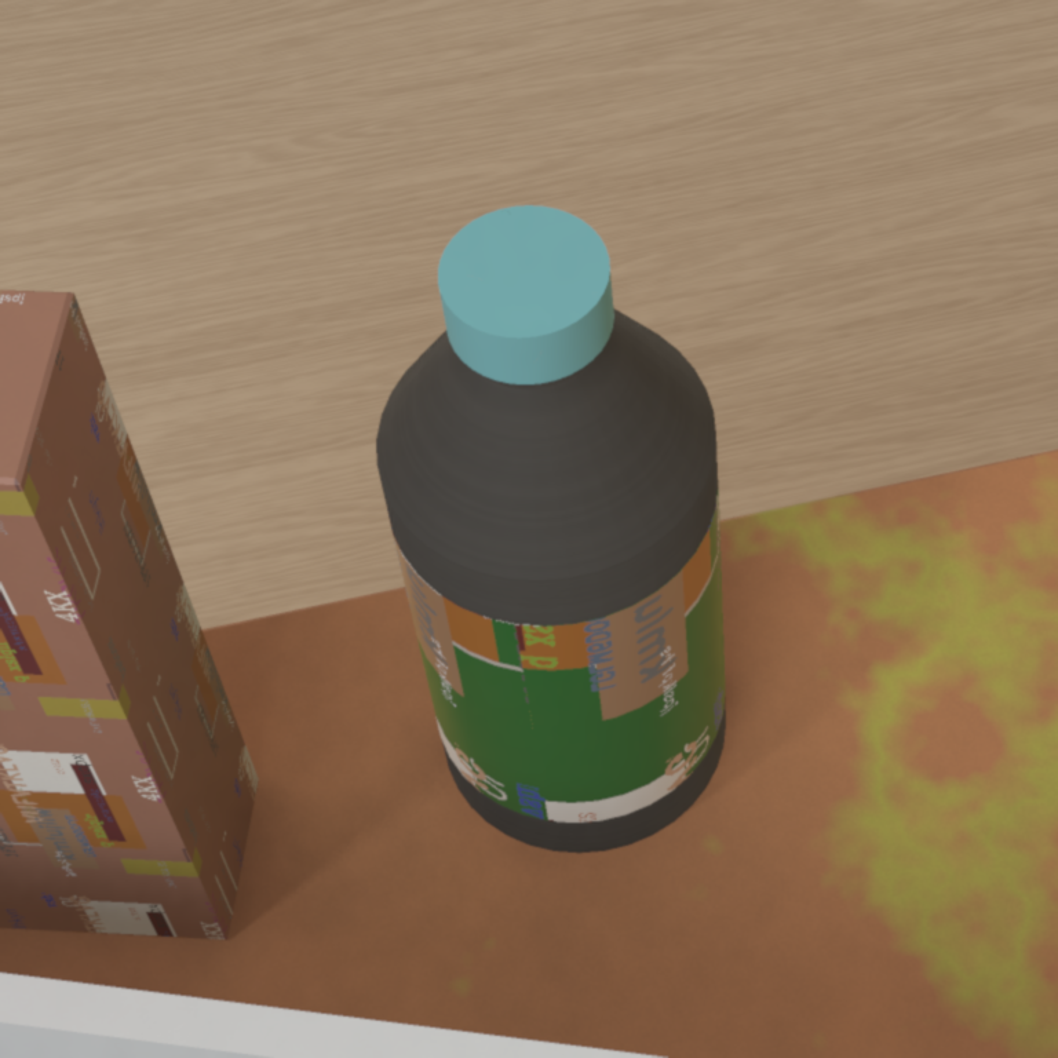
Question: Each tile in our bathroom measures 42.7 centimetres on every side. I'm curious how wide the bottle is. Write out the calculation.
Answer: Depth ≈ 45.6 cm
Edge pixels: (399, 564), (718, 492)
Size in pixels = √((718 − 399)² + (564 − 492)²) = 327 px
Focal length ≈ 2380 px
Real size = depth × size in pixels ÷ focal length = 45.6 × 327 ÷ 2380 = 6.3 cm
